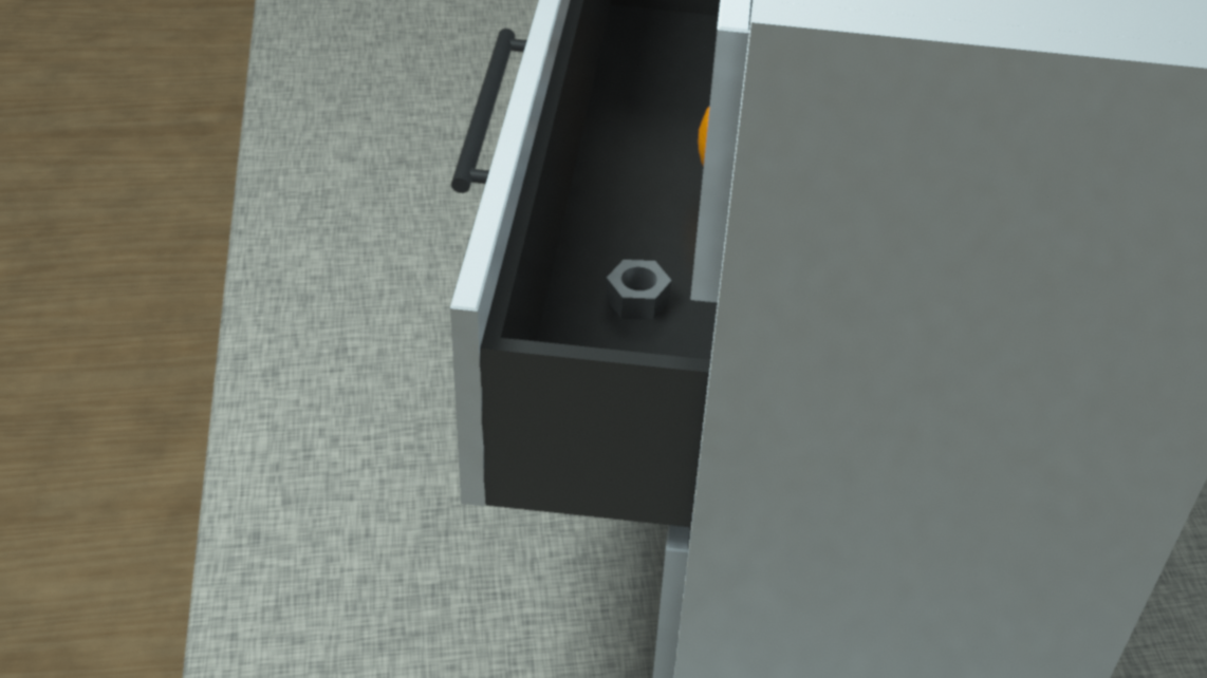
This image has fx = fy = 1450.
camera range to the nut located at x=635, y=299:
0.82 m
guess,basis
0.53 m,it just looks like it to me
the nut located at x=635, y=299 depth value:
0.82 m
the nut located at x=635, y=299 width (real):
0.04 m
